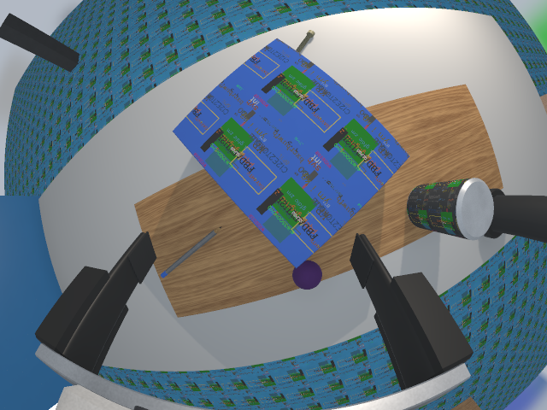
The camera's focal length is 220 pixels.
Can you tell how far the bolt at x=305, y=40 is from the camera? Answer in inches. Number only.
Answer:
10.9
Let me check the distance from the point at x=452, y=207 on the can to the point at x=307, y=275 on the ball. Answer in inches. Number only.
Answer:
7.3
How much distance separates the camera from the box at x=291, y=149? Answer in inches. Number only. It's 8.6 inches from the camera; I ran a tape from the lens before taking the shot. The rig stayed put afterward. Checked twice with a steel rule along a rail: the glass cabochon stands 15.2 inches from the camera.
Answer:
8.6
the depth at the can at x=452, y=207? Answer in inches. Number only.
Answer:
6.5
